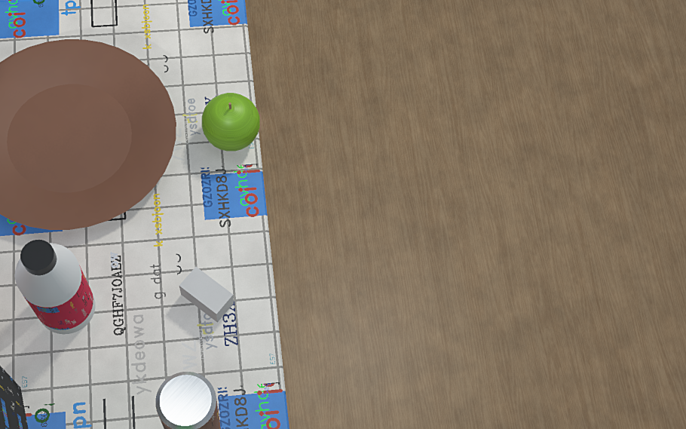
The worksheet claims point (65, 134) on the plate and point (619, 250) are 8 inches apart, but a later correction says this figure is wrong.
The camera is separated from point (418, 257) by 80 inches.
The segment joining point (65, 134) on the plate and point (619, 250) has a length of 55 inches.
